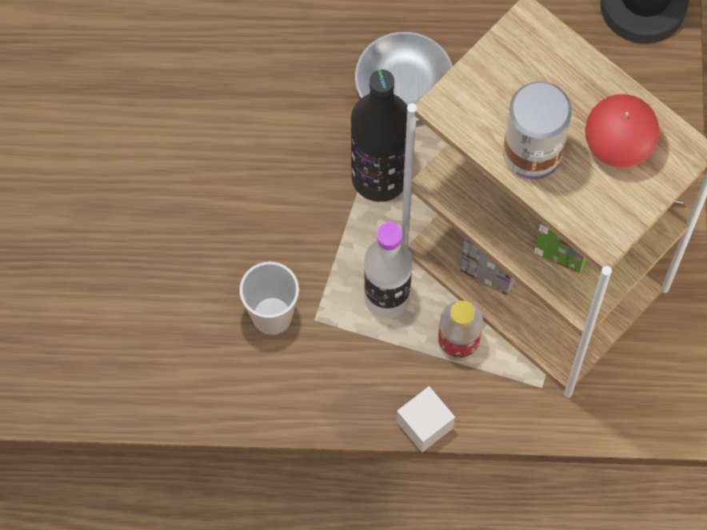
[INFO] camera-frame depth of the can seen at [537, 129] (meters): 2.3
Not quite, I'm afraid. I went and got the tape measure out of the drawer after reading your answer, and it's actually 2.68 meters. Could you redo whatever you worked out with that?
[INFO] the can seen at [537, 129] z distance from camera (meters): 2.68
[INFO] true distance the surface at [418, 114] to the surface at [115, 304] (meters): 0.71
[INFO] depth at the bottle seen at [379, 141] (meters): 3.18
